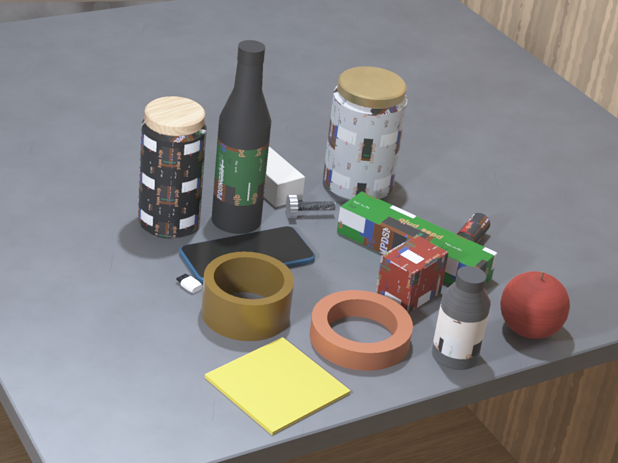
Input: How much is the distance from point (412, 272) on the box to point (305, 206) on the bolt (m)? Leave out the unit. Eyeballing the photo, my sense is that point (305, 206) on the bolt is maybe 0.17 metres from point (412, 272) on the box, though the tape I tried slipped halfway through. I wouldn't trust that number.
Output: 0.21
